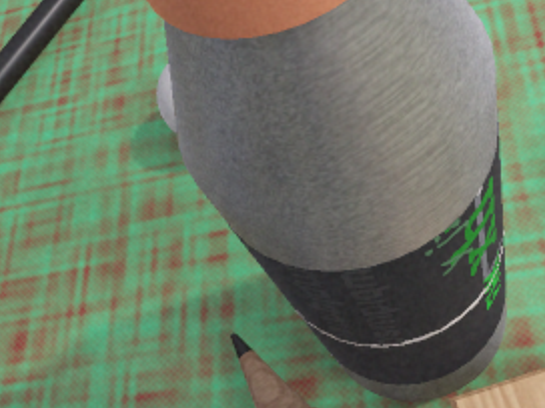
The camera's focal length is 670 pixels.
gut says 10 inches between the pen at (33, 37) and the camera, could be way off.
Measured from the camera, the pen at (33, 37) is 10.1 inches away.
